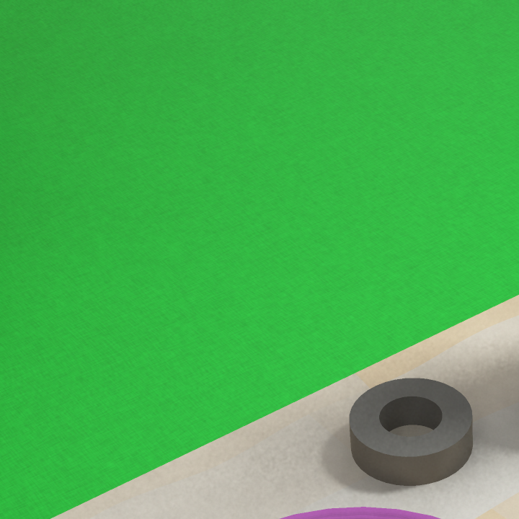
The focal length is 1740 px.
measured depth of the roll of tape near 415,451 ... 85.8 cm
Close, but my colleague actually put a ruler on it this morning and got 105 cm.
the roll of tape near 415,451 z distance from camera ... 105 cm
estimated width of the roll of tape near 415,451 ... 7.5 cm
